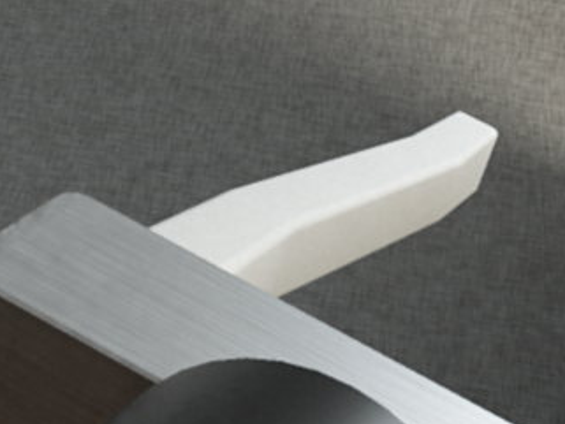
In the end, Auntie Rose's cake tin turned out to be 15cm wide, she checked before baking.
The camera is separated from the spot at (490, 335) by 162cm.
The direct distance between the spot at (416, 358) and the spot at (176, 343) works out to 118cm.
